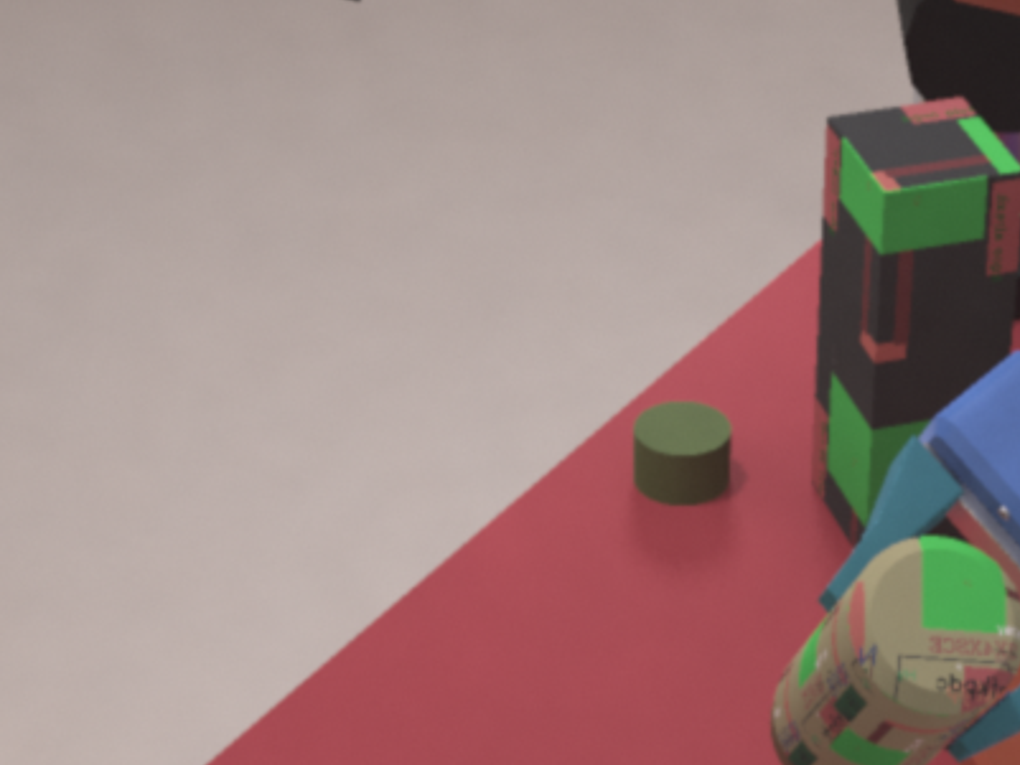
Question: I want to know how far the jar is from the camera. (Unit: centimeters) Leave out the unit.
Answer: 110.6

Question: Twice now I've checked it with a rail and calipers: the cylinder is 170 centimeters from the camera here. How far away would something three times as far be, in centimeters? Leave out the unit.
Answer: 510

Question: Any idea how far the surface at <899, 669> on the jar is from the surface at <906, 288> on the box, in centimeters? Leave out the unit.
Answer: 50.4

